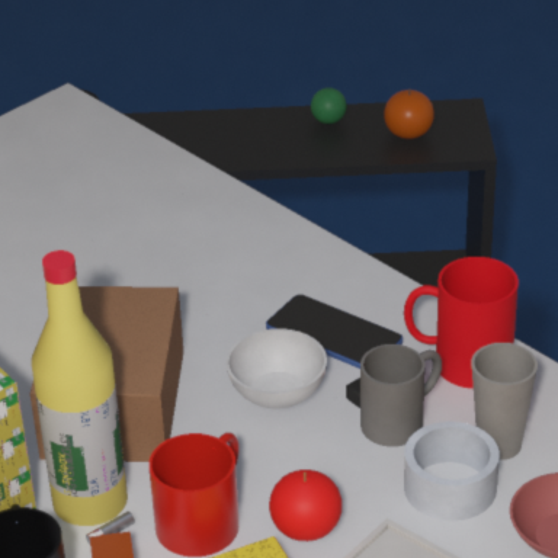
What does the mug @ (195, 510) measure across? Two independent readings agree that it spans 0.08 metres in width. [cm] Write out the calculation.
Actual size = 8.0 cm, as given
There's nothing to calculate: the width is 8.0 cm.
